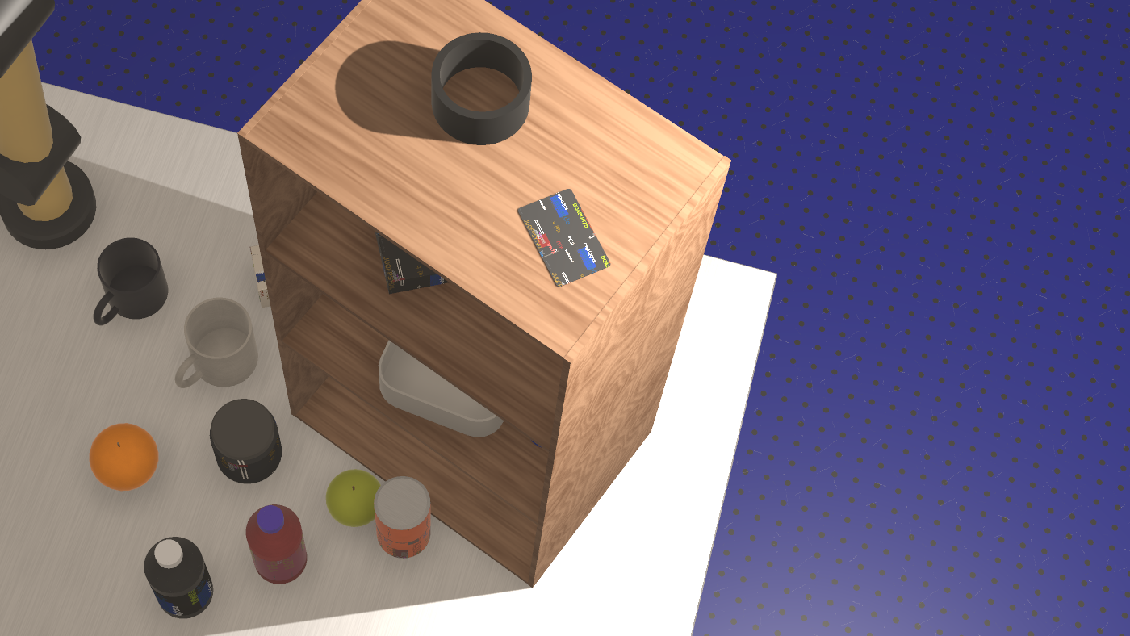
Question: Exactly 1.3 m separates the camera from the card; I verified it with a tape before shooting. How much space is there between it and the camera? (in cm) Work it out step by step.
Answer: Depth ≈ 130.0 cm (your figure)
Answer: 130.0 cm
